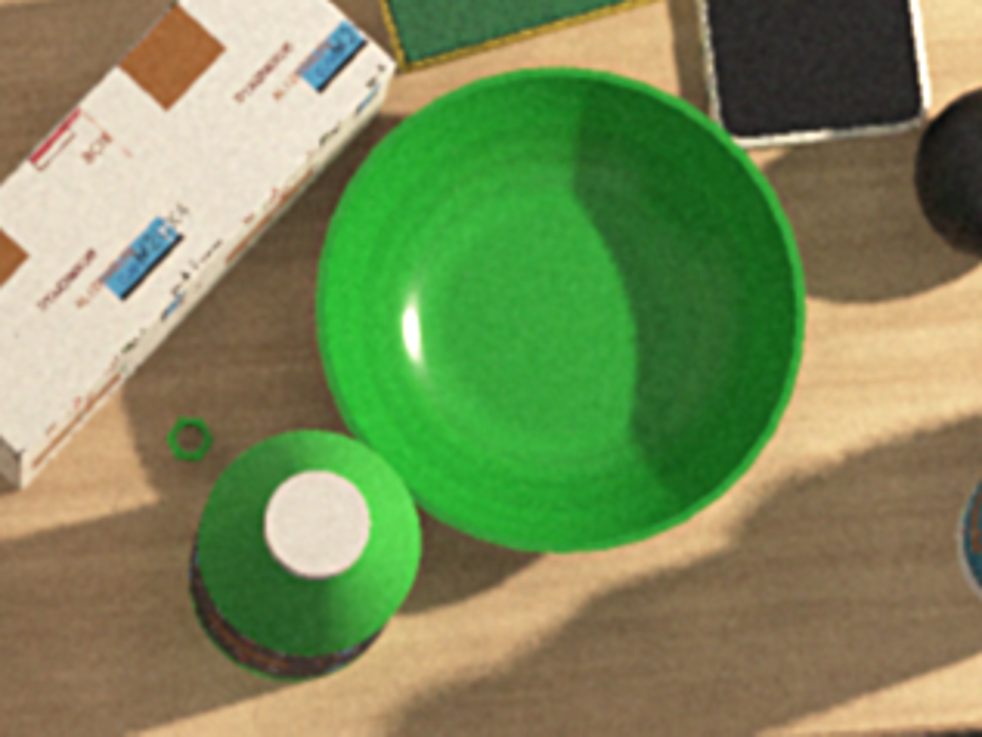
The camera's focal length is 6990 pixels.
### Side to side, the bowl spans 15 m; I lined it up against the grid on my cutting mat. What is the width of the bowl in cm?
About 15cm, going by the photo. Is 15 m a typo?

